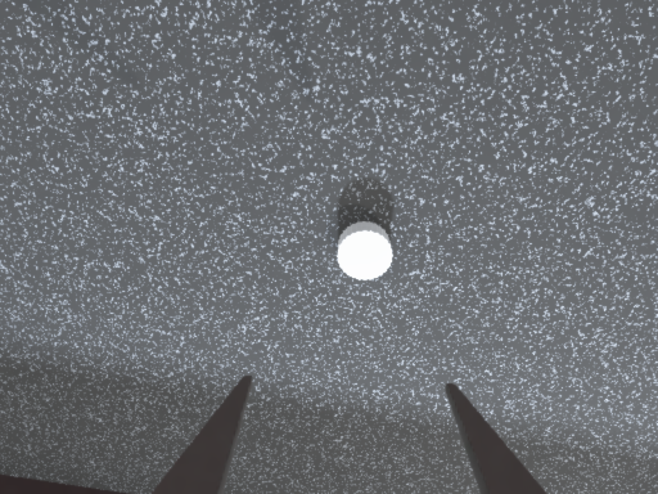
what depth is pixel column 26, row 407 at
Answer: 0.338 m.
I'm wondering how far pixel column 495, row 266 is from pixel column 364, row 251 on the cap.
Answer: 0.097 m.
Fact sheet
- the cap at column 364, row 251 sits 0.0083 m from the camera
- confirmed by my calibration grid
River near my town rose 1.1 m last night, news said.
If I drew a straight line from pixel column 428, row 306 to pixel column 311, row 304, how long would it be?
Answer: 0.089 m.
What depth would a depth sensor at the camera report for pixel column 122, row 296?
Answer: 0.276 m.
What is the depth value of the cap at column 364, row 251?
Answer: About 0.228 m, going by the photo. Is 0.0083 m a typo?
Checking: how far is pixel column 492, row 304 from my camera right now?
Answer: 0.259 m.
